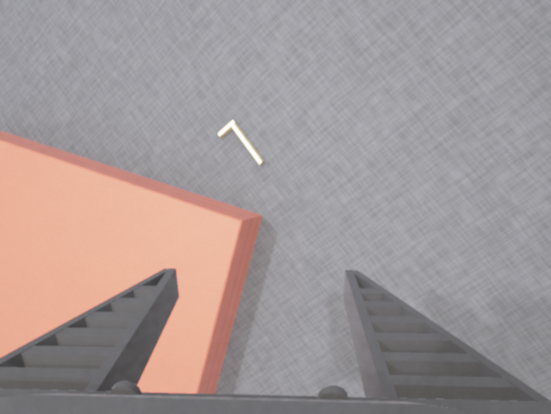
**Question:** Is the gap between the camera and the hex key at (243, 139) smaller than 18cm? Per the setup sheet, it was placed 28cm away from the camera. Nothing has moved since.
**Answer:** nope

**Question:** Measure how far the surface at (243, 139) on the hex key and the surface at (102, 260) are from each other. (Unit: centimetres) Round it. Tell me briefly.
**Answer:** It comes to 14cm.

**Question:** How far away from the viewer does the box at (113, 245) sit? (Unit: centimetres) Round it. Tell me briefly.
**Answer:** 27cm from the camera.

